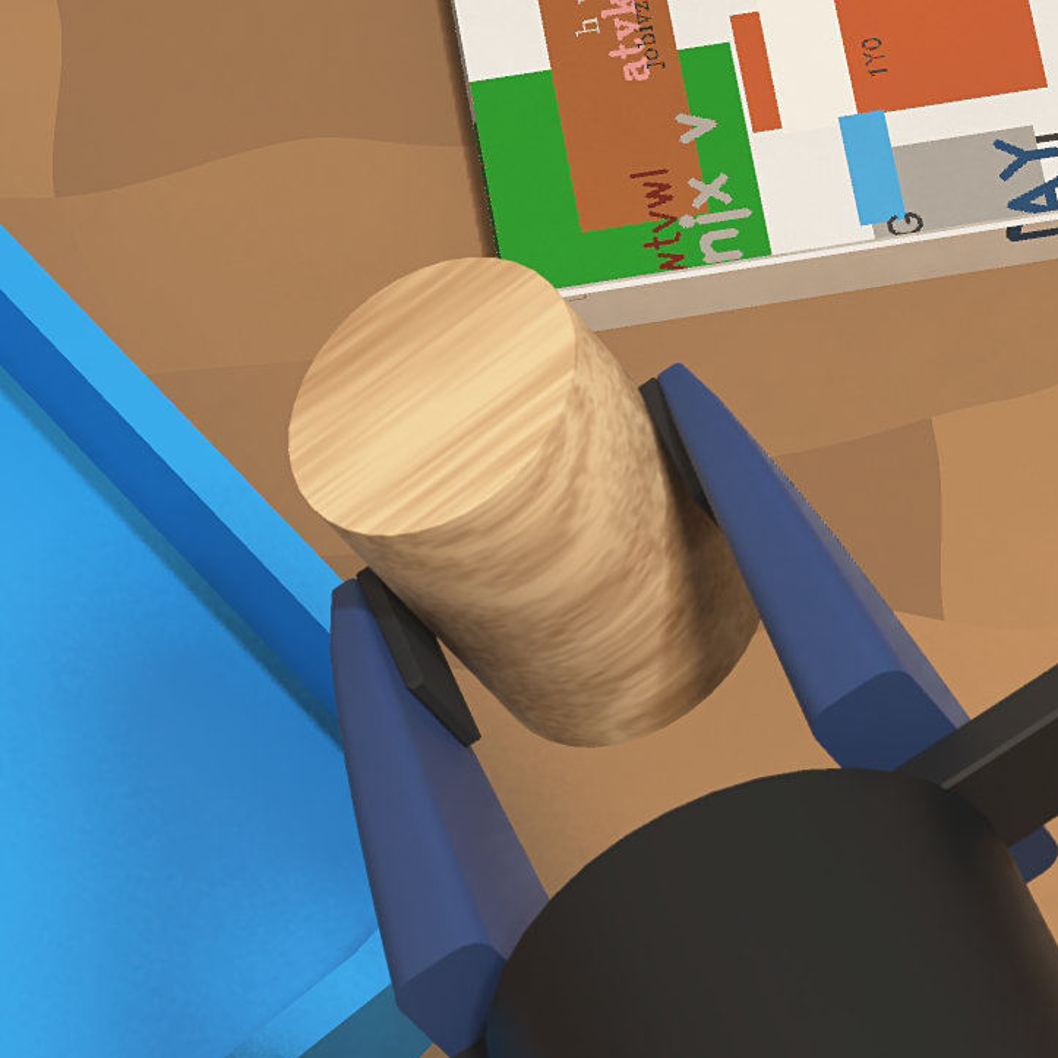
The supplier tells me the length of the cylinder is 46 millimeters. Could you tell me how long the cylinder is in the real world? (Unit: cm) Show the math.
Real size ≈ 4.6 cm (as stated)
No estimate is needed, so the answer is 4.6 cm.
